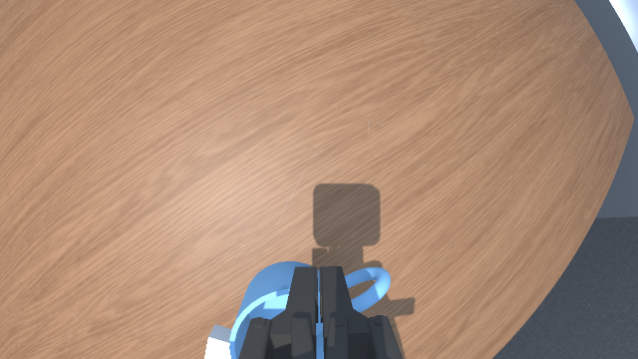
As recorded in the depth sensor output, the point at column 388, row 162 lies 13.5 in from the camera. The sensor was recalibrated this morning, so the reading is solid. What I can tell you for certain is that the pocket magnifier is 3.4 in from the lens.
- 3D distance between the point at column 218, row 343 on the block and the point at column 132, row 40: 16.2 in
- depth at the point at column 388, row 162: 13.5 in
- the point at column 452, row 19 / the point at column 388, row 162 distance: 11.3 in
